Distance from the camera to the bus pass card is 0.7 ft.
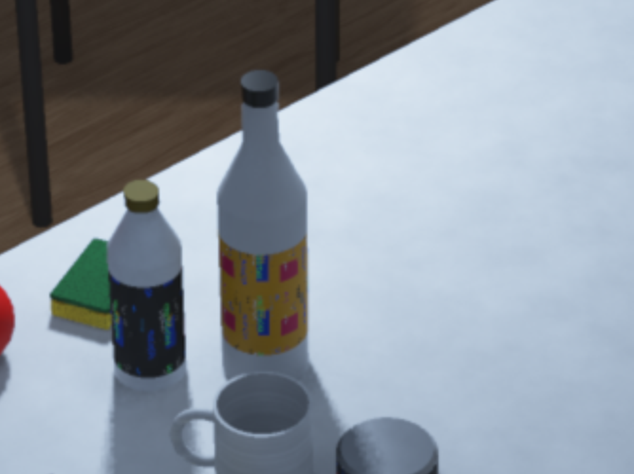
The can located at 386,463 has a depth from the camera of 8.7 ft.
